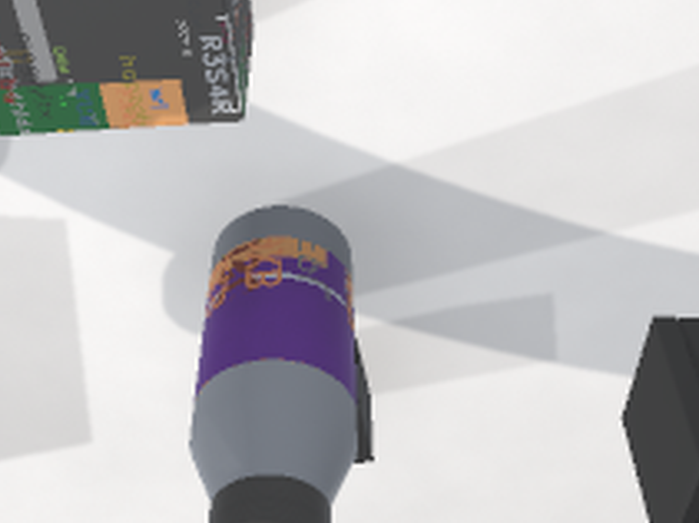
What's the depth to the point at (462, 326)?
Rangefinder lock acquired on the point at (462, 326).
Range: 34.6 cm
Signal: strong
34.6 cm
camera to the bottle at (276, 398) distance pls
25.3 cm
